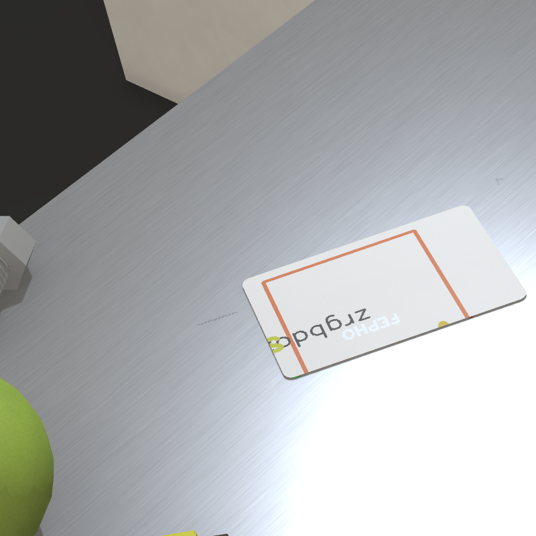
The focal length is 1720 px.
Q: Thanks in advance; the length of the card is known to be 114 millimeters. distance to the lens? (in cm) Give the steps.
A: Actual size ≈ 11.4 cm (from the question)
Edge pixels: (263, 331), (498, 250)
Apparent size = √((498 − 263)² + (331 − 250)²) = 249 px
Distance from the camera = focal length × actual size / apparent size = 1720 × 11.4 / 249 = 78.7 cm
